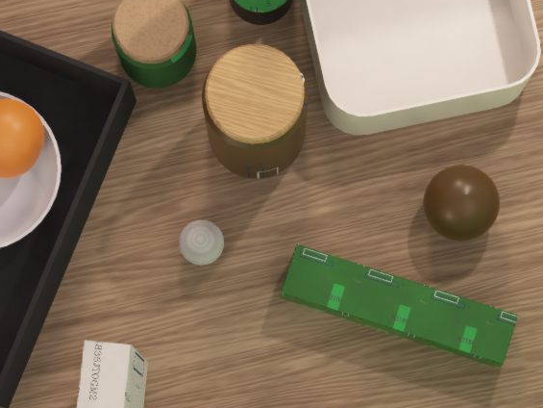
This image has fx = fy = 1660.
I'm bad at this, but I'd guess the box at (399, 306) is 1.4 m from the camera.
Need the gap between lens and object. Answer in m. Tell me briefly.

Estimated at 1.44 m.

